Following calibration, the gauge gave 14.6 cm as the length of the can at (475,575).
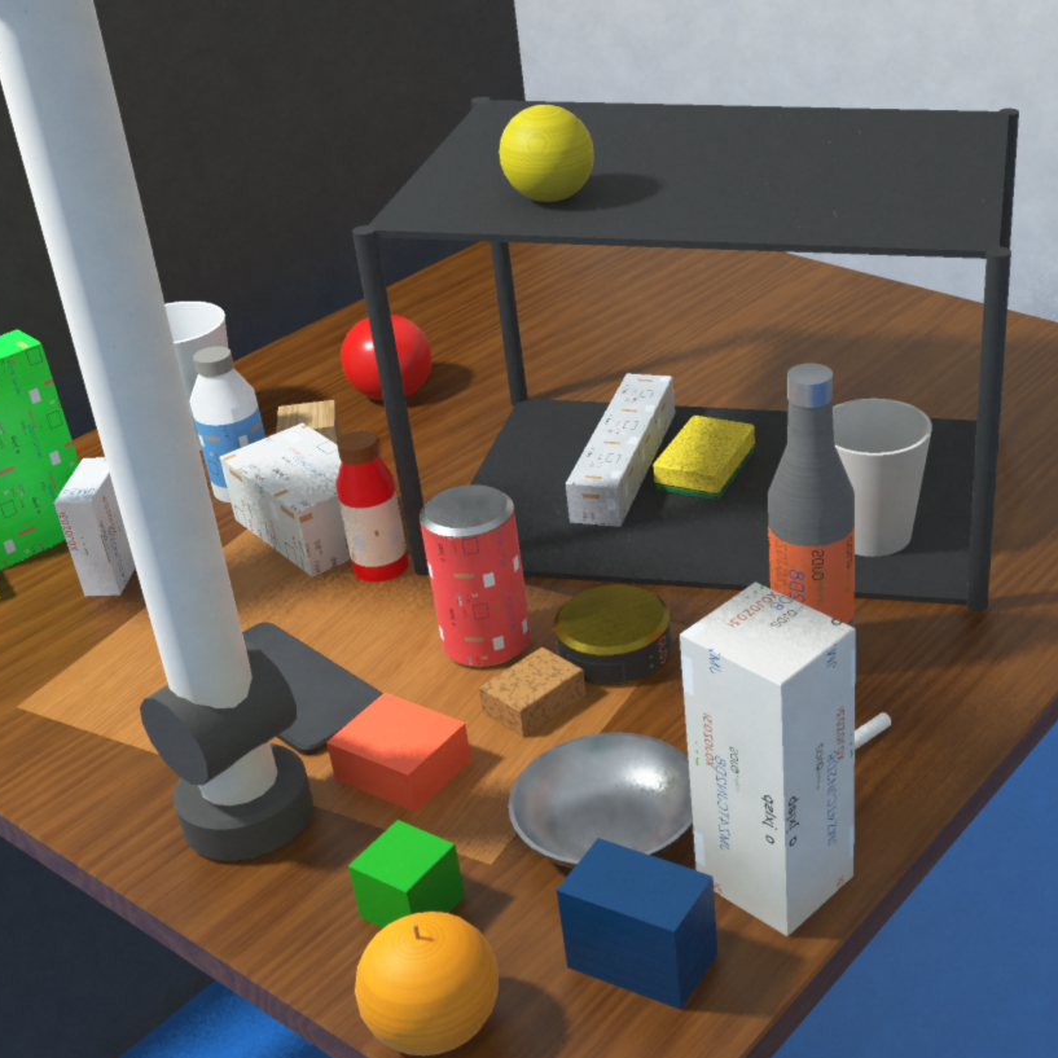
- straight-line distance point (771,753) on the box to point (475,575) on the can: 36.9 cm.
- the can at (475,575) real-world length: 14.6 cm.
